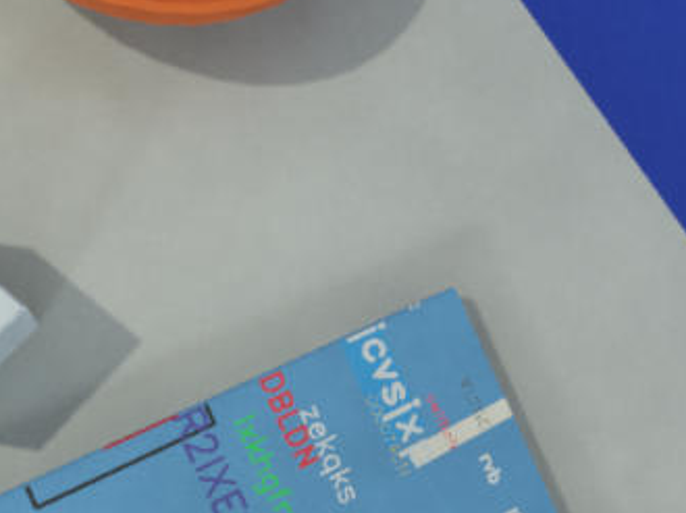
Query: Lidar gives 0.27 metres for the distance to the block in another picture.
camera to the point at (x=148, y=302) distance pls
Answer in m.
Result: 0.268 metres.
